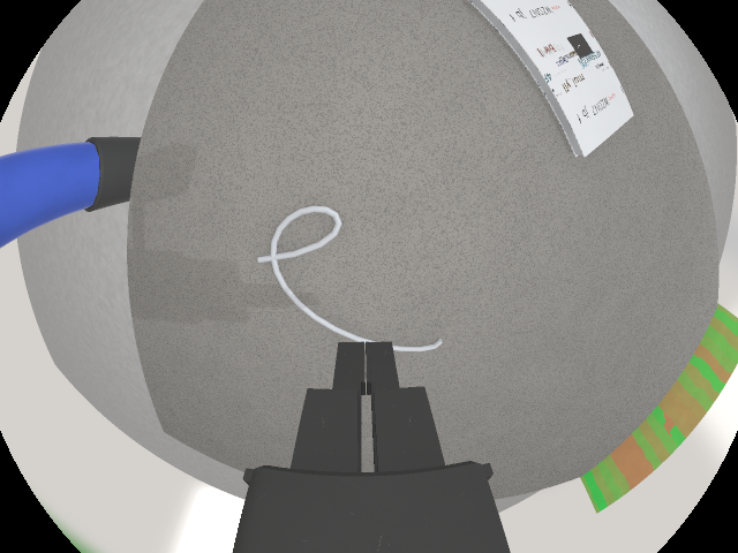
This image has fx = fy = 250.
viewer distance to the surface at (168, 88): 0.13 meters.
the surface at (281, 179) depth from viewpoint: 0.17 meters.
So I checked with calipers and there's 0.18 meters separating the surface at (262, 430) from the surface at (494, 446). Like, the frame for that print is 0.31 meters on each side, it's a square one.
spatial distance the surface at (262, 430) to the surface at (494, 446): 0.18 meters.
